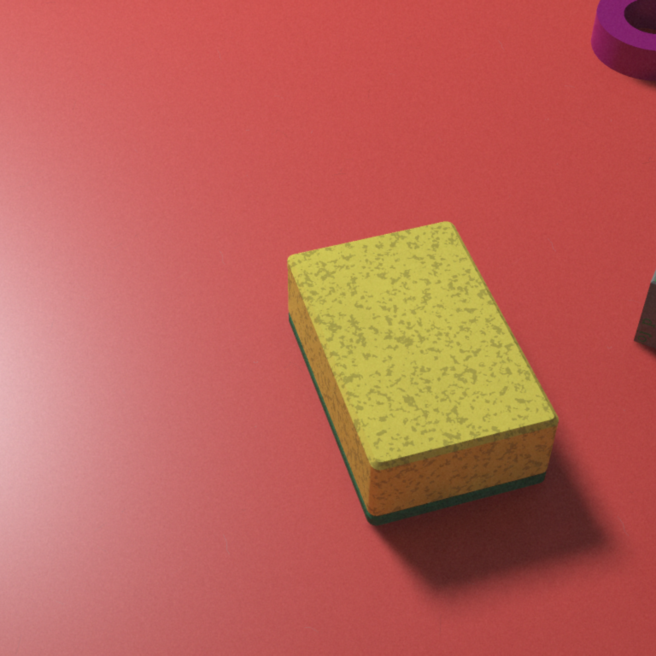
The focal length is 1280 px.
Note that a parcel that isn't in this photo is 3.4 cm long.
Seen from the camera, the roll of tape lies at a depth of 65.4 cm.
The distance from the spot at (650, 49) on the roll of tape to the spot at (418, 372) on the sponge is 26.7 cm.
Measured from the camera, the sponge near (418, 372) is 48.8 cm away.
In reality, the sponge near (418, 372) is 8.1 cm wide.
